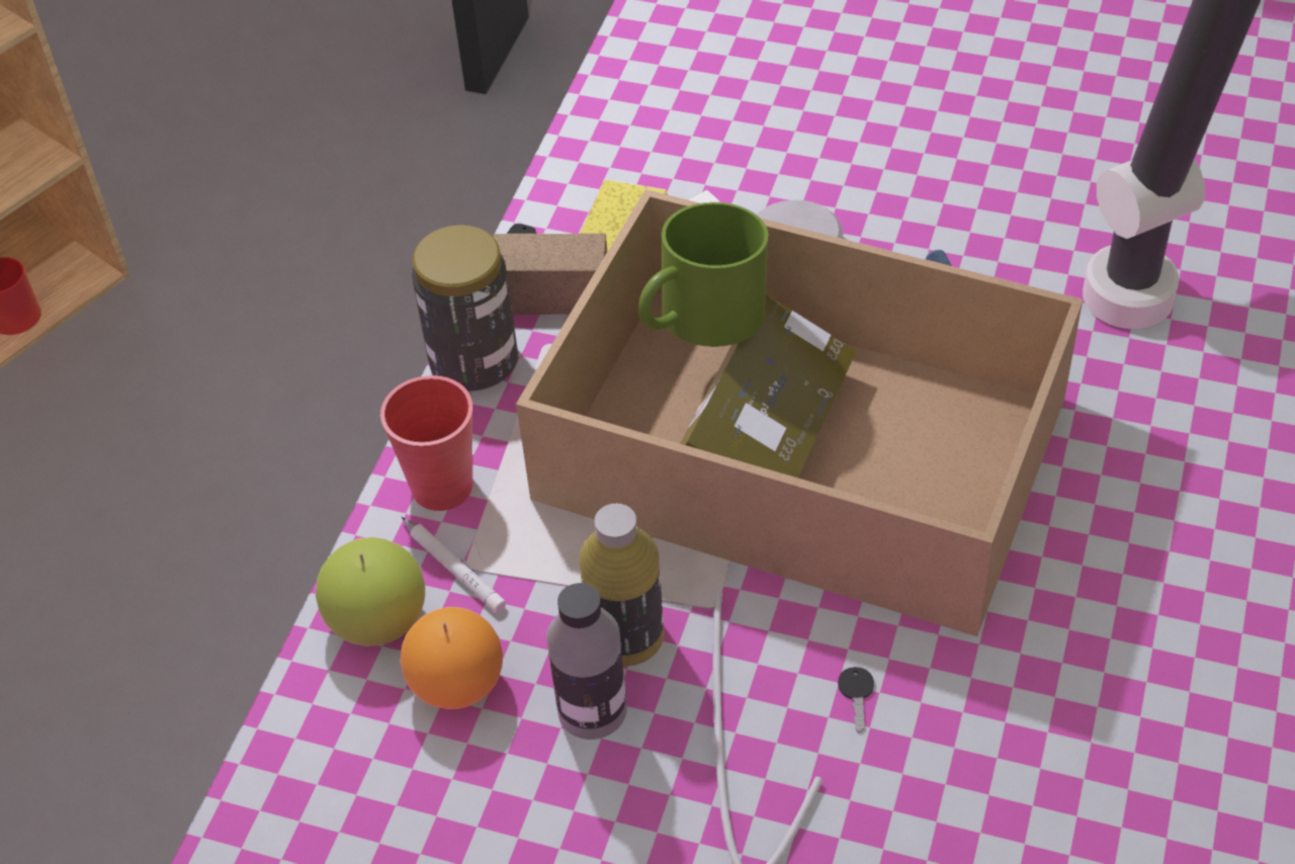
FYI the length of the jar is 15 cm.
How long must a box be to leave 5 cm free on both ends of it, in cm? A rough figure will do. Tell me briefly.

It works out to 25 cm.

